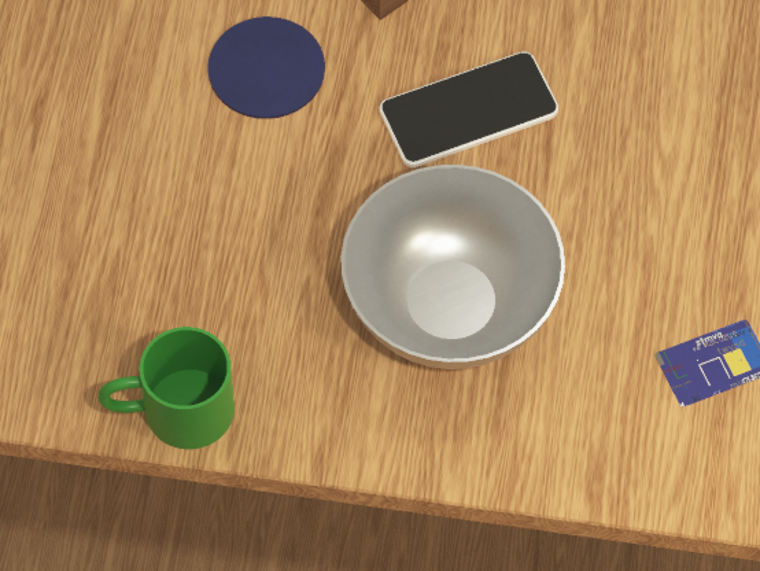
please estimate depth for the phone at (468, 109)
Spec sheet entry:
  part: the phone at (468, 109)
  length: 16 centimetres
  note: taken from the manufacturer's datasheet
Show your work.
Physical size = 16.0 cm (as stated)
Endpoints: (391, 136), (545, 82)
Apparent size = √((545 - 391)² + (136 - 82)²) = 163 px
Focal length ≈ 3190 px
Distance = focal length · physical size / apparent size = 3190 · 16.0 / 163 = 313.1 cm
